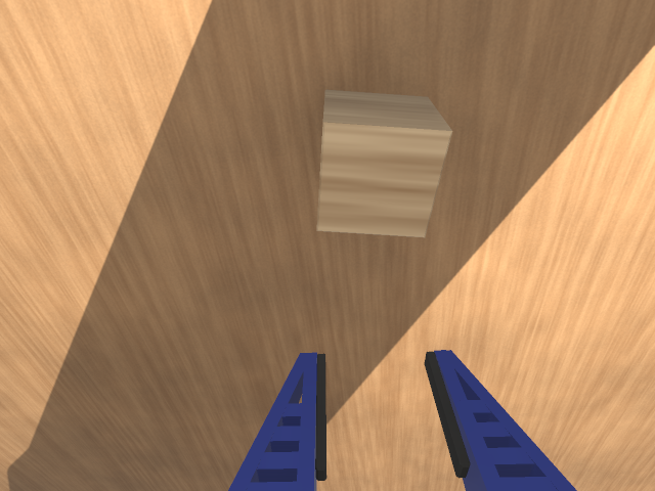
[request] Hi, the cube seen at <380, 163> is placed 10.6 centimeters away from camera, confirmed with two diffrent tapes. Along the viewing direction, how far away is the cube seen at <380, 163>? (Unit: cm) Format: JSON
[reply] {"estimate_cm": 10.6}
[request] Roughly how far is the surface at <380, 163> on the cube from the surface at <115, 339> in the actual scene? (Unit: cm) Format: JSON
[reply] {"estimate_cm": 17.5}
